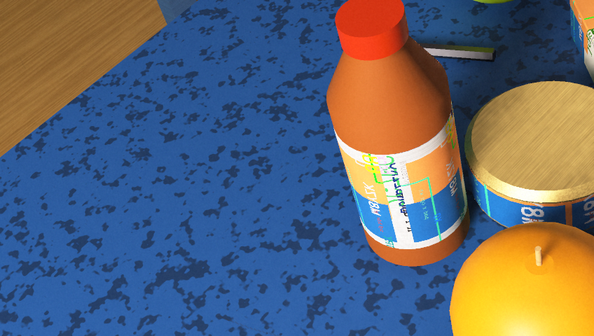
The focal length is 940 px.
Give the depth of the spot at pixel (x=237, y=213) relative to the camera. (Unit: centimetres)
53.8 centimetres
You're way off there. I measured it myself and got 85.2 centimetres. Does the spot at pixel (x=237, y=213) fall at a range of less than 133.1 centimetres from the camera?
yes
